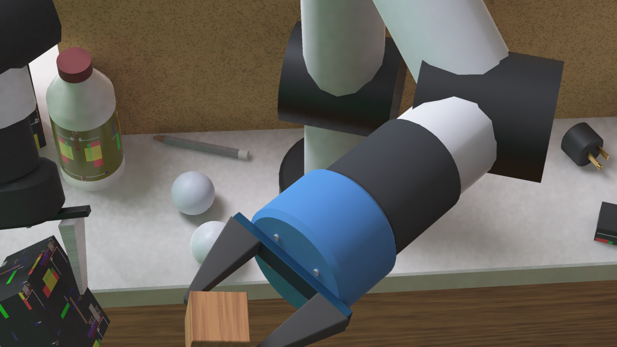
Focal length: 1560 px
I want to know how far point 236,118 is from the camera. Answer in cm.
147 centimeters from the camera.
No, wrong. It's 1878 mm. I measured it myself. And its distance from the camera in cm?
187.8 centimeters.
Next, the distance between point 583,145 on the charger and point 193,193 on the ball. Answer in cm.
Straight line: 46.1 centimeters.
